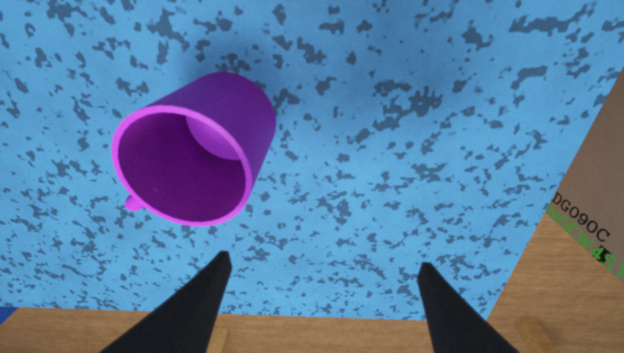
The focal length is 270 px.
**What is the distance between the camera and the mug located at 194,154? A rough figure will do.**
approximately 20 centimetres

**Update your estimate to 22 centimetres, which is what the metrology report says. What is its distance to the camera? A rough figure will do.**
22 centimetres

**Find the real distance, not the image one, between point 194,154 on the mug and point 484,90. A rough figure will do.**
approximately 23 centimetres

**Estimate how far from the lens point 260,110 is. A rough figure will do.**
approximately 19 centimetres

